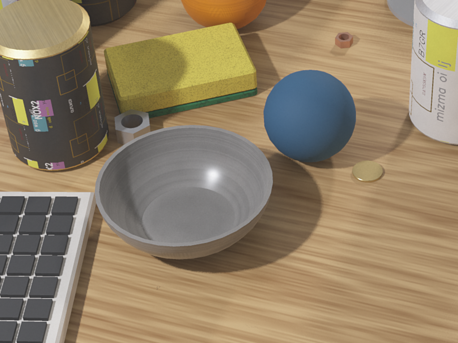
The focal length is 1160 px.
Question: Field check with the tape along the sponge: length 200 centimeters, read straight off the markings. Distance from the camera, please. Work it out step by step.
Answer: 200 centimeters can't be right, so I'll go by the picture.
Physical span ≈ 11.0 cm
Edges: (111, 86), (250, 58)
Apparent span = sqrt((250 - 111)^2 + (86 - 58)^2) = 142 px
Distance = focal length * physical span / apparent span = 1160 * 11.0 / 142 = 89.9 cm
